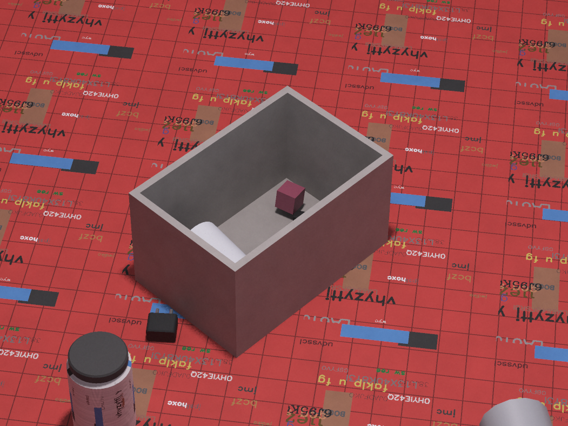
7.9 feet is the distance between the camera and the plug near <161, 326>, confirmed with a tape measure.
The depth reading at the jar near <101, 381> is 7.2 feet.
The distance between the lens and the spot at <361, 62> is 9.3 feet.
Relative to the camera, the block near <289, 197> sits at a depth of 8.4 feet.
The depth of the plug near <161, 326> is 7.9 feet.
